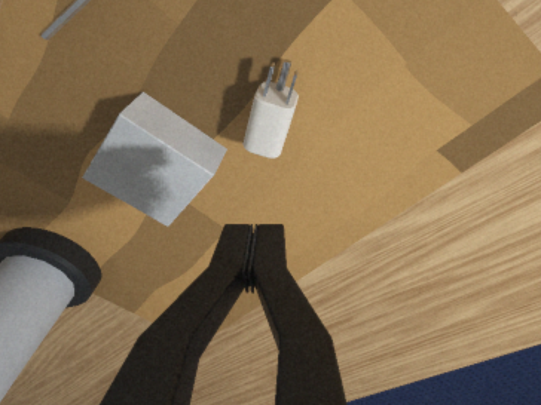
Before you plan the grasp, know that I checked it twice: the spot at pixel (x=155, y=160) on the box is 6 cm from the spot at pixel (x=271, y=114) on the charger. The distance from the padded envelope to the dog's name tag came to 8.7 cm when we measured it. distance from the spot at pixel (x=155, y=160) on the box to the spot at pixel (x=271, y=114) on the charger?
6 cm

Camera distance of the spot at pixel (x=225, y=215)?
Around 22.1 cm

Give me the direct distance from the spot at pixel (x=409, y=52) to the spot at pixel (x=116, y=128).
Around 12.7 cm

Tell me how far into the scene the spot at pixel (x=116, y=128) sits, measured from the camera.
Around 16.3 cm

